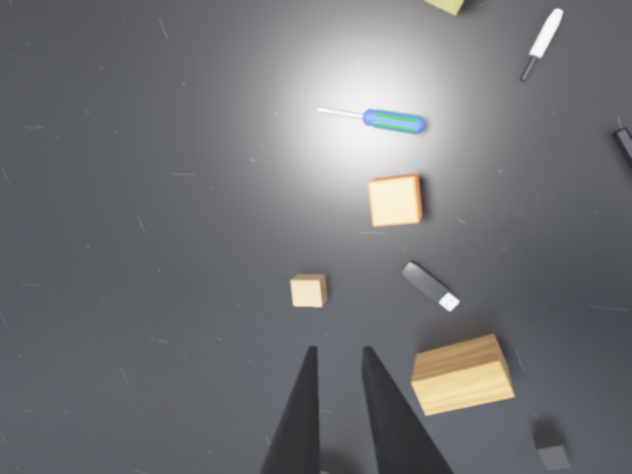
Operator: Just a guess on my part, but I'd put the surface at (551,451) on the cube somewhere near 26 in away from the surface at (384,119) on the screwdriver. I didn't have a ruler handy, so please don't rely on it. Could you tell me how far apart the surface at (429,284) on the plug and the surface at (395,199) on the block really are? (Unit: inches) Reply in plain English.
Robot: roughly 3 in
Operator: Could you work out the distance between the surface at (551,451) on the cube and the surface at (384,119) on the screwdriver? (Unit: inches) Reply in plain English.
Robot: Around 12 in.
